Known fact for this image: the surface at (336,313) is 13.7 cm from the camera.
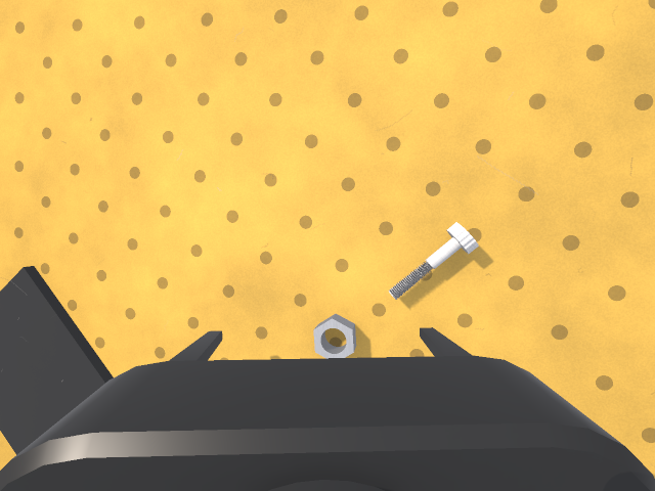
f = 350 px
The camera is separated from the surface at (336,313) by 13.7 cm.
